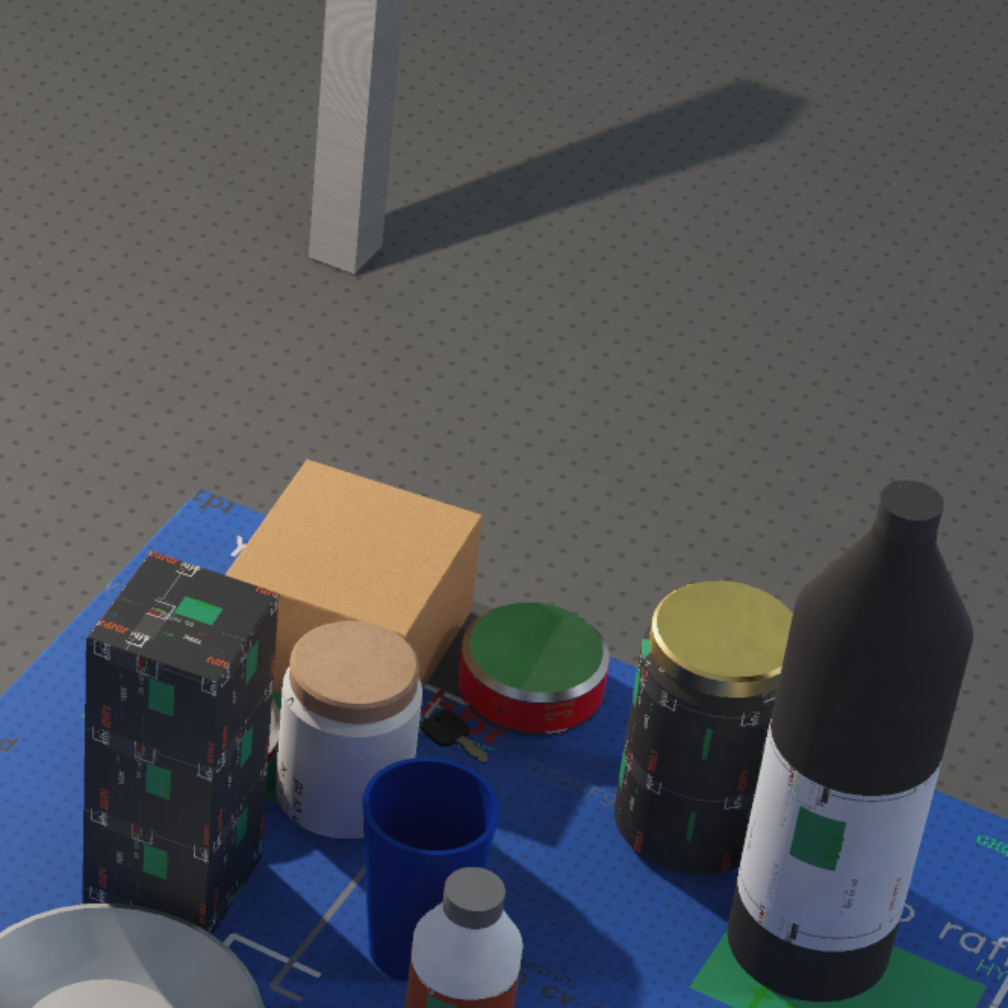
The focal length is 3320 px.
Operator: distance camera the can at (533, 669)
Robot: 190 centimetres
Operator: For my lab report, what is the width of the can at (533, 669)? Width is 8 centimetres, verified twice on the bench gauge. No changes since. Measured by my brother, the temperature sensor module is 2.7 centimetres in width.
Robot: 8 centimetres
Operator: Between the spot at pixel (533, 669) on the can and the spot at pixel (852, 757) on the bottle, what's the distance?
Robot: 27 centimetres
